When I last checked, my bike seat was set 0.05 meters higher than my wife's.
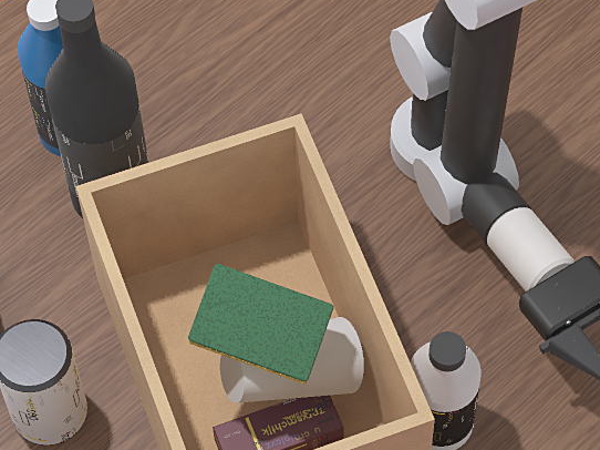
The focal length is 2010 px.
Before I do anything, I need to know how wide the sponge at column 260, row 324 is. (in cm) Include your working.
Distance from the camera: about 163.5 cm
Endpoints: (246, 362), (274, 284)
Size in pixels = sqrt((274 - 246)^2 + (362 - 284)^2) = 83 px
True size = distance from the camera * size in pixels / focal length = 163.5 * 83 / 2010 = 6.8 cm
